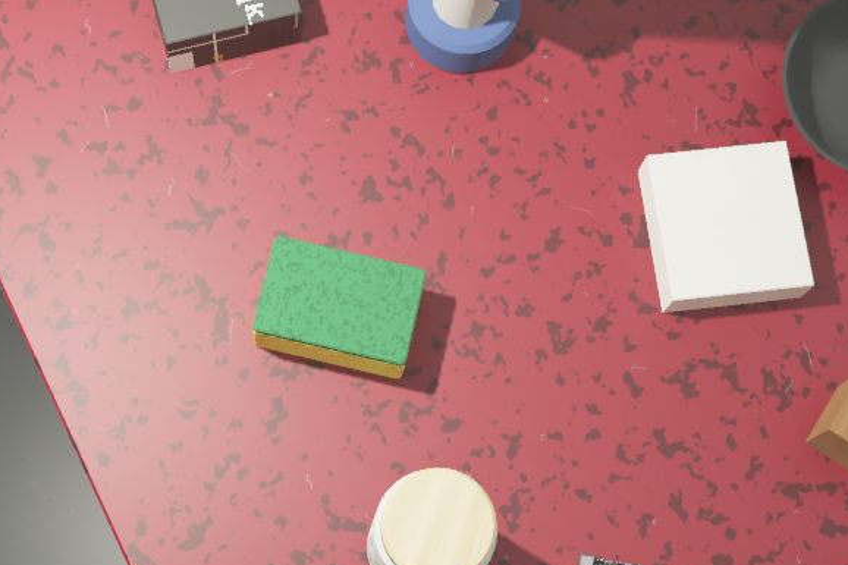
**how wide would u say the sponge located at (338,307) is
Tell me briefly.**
That'd be about 9.2 centimeters.

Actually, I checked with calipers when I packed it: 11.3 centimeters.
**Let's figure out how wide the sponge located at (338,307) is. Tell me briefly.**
Based on your figure, 11.3 centimeters.

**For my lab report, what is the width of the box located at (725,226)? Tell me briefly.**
11.4 centimeters wide.

